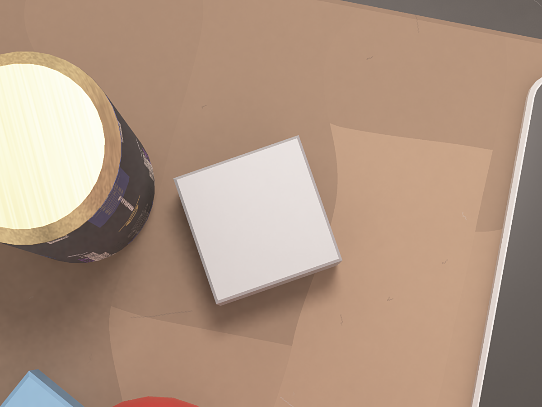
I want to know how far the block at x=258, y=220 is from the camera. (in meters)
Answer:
around 0.53 m
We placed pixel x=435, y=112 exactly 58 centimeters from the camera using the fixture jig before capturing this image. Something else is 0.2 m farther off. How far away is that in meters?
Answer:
0.78 m
